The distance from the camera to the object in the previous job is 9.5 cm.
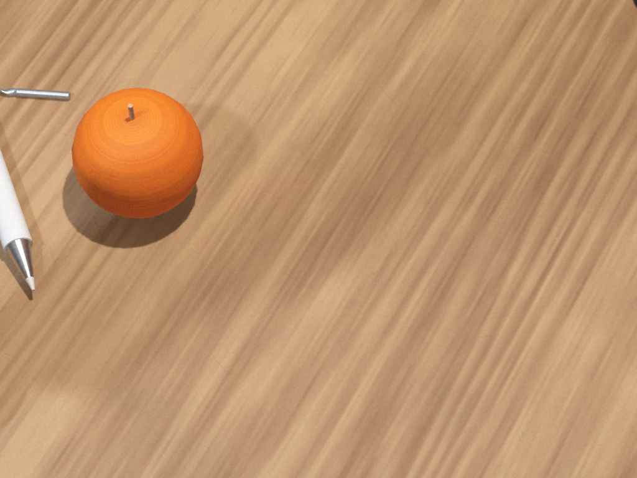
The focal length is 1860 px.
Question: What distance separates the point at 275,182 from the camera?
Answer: about 95 cm

